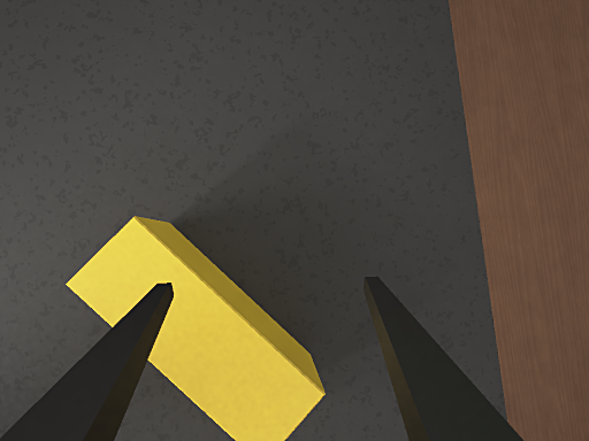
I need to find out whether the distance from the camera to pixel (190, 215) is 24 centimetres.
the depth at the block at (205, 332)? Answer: 20 centimetres
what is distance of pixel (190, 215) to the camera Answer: 28 centimetres
